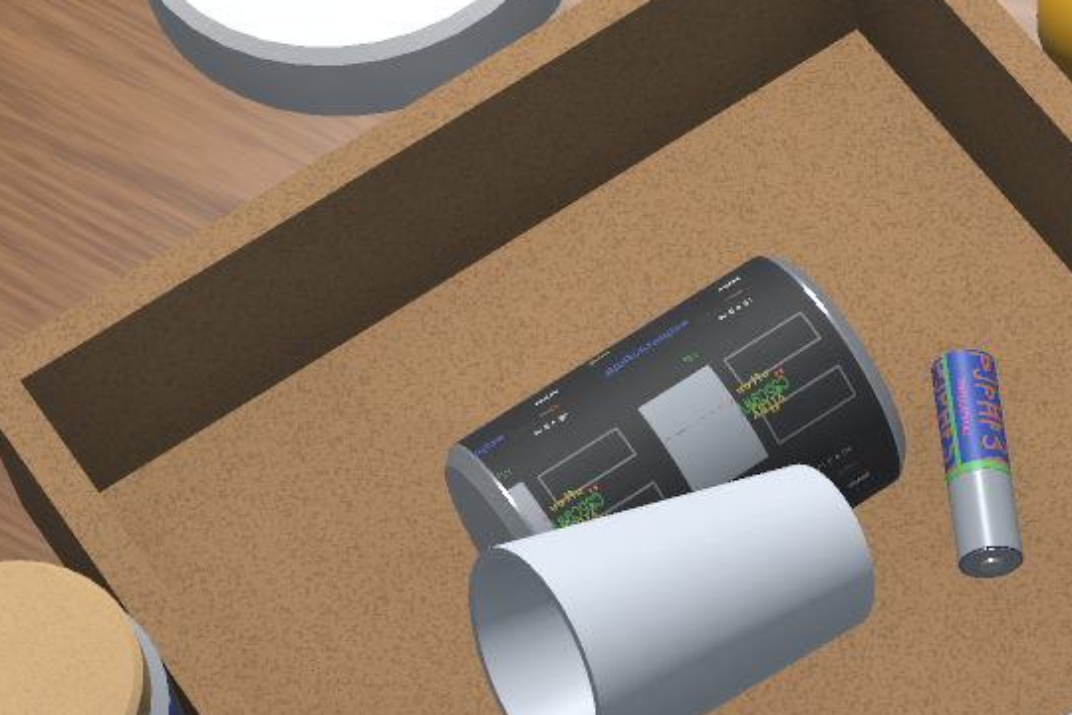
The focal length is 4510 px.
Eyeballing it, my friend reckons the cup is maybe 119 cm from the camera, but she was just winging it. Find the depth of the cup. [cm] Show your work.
Actual span ≈ 10.5 cm
Endpoints: (494, 691), (837, 491)
Apparent span = √((837 - 494)² + (691 - 491)²) = 397 px
Depth = focal length · actual span / apparent span = 4510 · 10.5 / 397 = 119.3 cm
